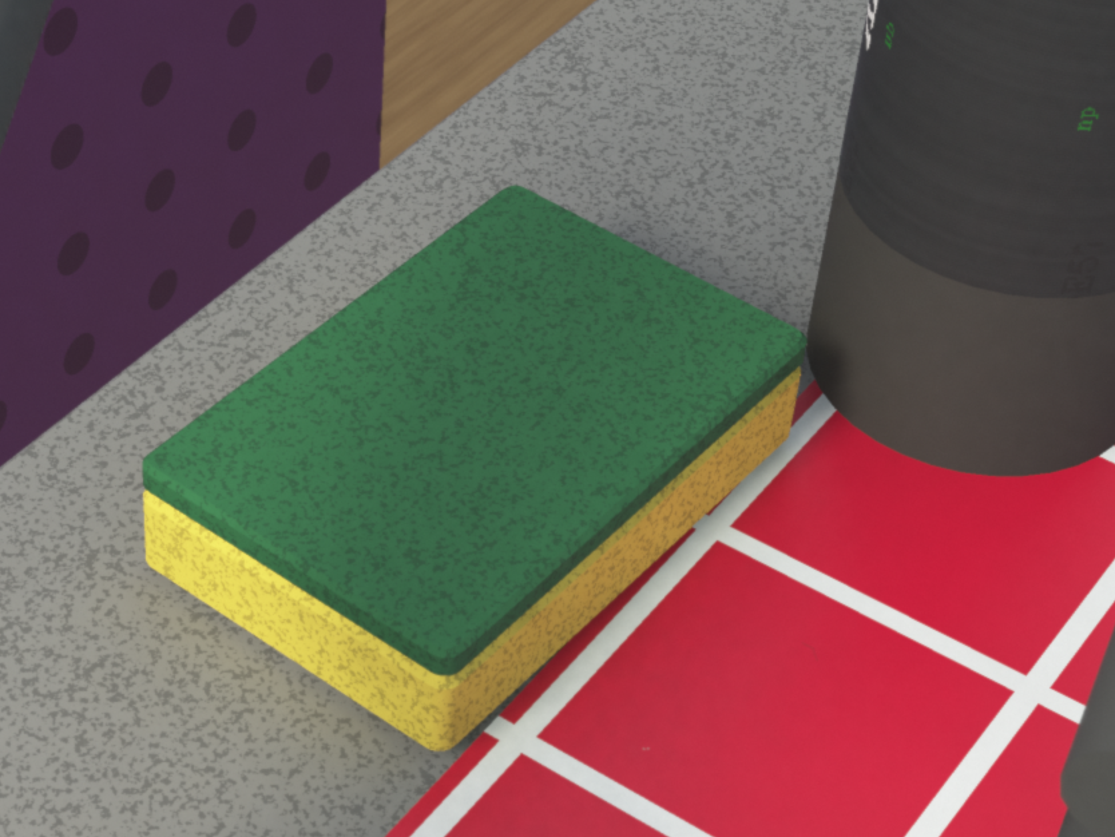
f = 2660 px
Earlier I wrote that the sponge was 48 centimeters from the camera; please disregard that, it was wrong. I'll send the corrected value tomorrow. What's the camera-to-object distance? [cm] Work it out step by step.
Physical span: about 6.7 cm
Edges: (345, 307), (613, 598)
Apparent span = sqrt((613 - 345)^2 + (598 - 307)^2) = 396 px
Depth = focal length * physical span / apparent span = 2660 * 6.7 / 396 = 45.0 cm
